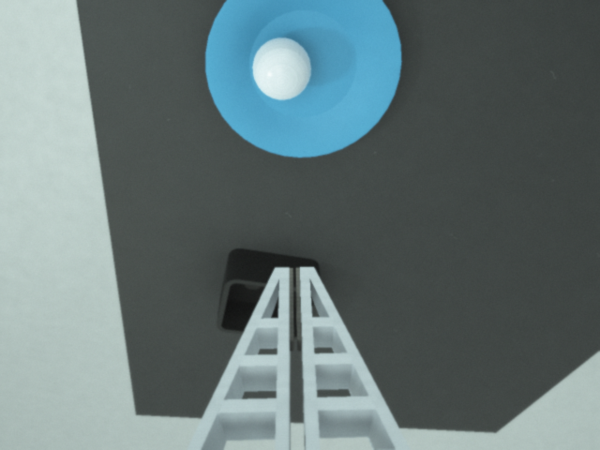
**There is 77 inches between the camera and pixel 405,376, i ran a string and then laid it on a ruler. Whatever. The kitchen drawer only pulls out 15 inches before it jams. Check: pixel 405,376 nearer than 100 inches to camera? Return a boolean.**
True

